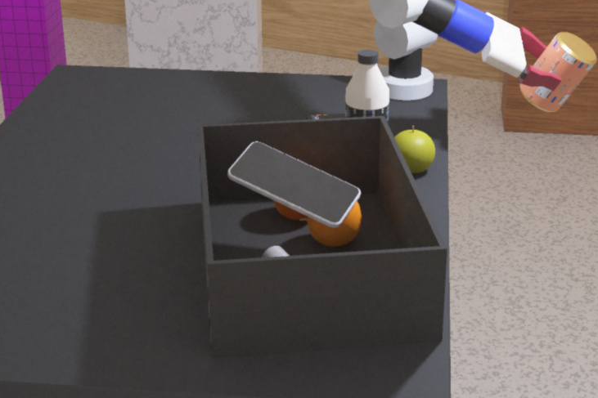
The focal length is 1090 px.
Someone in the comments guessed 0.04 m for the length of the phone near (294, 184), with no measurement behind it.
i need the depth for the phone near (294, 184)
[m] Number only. 1.39
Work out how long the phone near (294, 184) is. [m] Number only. 0.16
